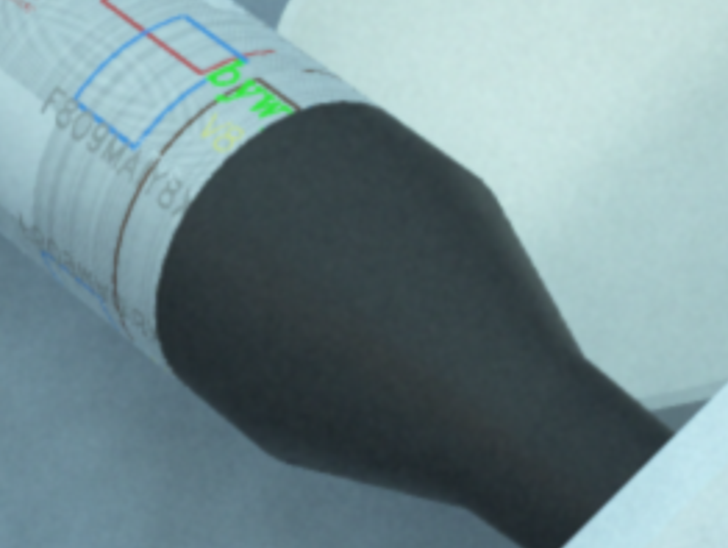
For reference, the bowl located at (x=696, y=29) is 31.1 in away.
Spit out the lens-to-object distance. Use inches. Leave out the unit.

31.1

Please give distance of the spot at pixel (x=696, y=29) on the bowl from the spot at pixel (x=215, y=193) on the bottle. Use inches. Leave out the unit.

6.4

